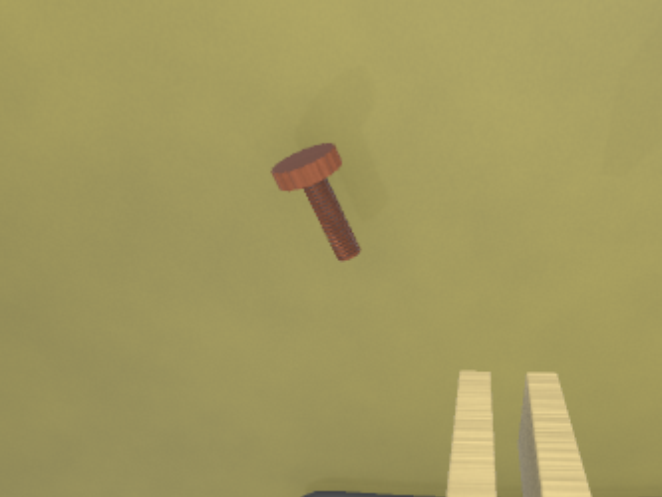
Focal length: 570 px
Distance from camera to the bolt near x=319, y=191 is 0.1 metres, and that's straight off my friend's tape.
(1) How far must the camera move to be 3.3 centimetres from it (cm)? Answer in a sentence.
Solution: It works out to 6.7 centimetres.
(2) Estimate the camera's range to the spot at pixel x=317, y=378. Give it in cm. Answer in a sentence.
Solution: It's 13 centimetres away.
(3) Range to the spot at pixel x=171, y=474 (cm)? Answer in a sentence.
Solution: The camera is 15.5 centimetres from the spot at pixel x=171, y=474.
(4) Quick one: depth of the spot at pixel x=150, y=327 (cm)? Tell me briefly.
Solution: 13.2 centimetres from the camera.
